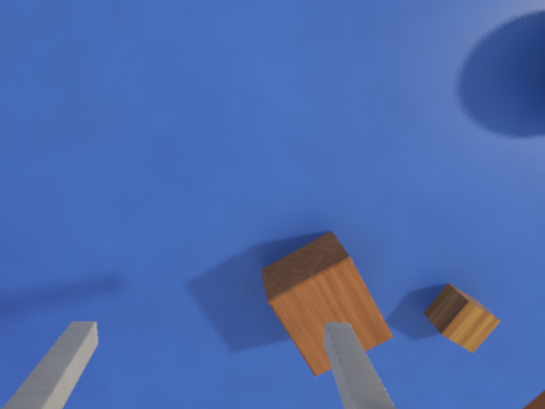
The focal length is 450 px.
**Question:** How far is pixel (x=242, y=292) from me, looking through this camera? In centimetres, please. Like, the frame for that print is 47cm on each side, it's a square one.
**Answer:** 24.3cm

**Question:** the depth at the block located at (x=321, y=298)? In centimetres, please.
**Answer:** 20.7cm

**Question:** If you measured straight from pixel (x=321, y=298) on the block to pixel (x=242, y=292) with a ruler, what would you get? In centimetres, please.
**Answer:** 5.4cm

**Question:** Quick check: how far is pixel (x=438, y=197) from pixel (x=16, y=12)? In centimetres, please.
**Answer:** 21.8cm

